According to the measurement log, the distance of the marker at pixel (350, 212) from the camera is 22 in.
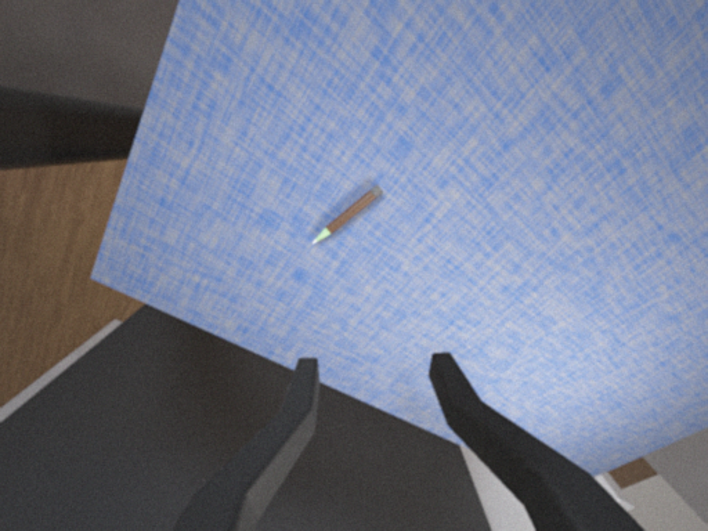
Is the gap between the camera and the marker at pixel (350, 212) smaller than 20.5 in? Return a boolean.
False
